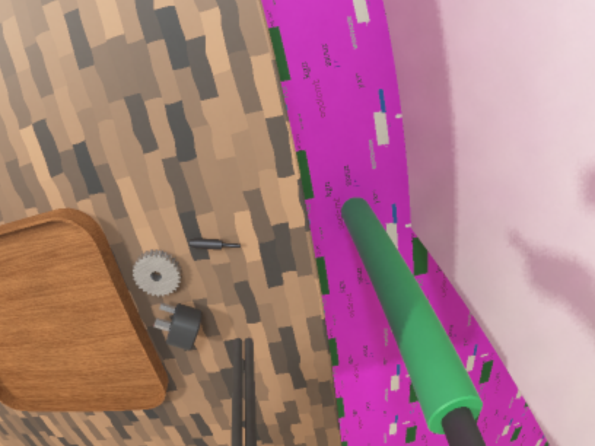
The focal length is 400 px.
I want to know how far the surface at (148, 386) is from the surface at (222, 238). Around 24.2cm.
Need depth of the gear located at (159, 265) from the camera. Around 37.5cm.
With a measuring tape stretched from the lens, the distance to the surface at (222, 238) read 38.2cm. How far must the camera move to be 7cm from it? 31.2cm.
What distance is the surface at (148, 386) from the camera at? Around 45.9cm.
